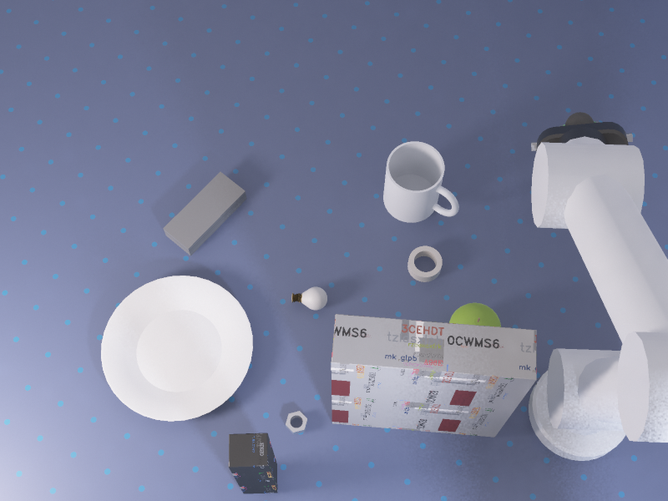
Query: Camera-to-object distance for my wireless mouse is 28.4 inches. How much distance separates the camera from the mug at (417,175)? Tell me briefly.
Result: Looks like 55.2 inches.
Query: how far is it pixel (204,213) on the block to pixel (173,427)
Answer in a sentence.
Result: I get 11.9 inches.
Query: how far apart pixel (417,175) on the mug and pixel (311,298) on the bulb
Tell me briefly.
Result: Around 9.9 inches, point to point.
